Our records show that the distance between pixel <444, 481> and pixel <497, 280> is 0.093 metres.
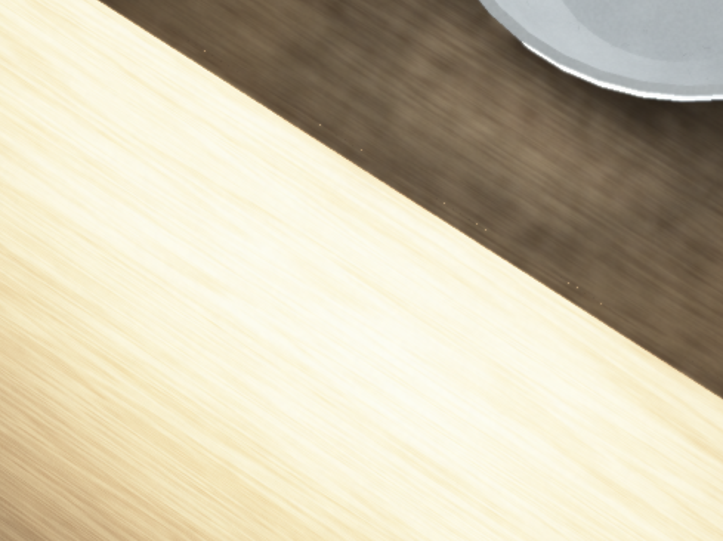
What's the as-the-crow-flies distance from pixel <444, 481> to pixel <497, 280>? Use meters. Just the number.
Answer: 0.093
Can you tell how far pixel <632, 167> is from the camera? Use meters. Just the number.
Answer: 0.594
